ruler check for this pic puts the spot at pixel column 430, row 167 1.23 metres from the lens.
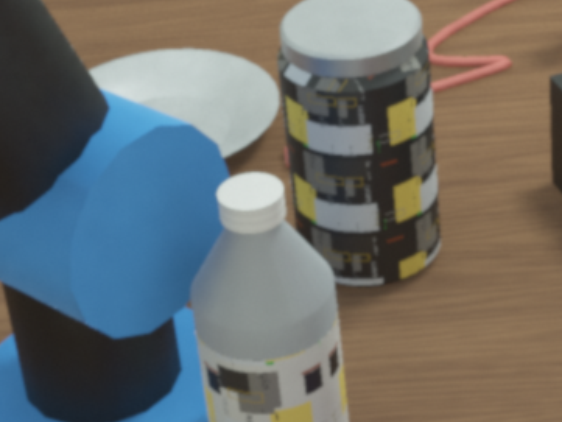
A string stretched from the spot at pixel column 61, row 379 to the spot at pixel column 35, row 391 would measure 0.03 metres.
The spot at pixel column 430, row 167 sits 1.23 metres from the camera.
